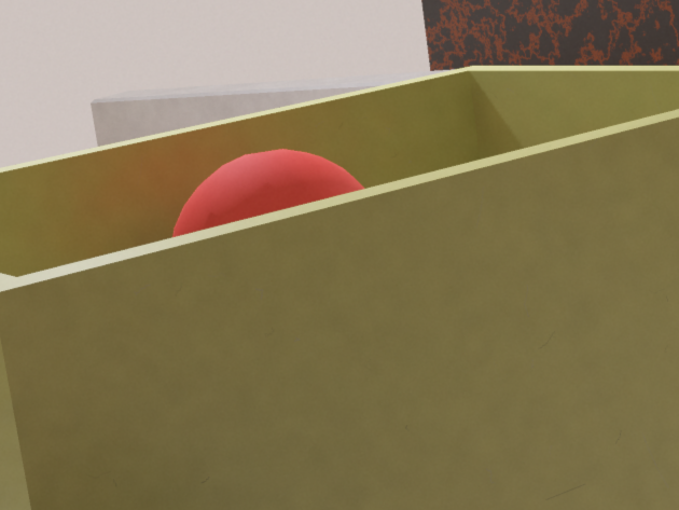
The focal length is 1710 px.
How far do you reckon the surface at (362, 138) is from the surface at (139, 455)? 28.1cm.
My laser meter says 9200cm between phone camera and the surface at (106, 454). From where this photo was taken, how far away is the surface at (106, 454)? That 9200cm doesn't fit this picture. I'd estimate 39.3cm.
